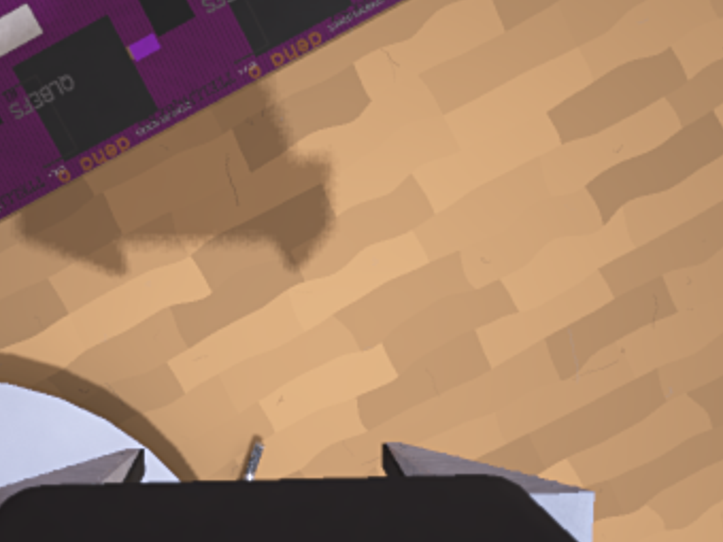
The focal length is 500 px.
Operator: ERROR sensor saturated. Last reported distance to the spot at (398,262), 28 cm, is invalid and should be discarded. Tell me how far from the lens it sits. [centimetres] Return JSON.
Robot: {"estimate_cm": 23.9}
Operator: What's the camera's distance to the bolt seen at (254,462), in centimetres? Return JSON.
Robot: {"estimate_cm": 22.3}
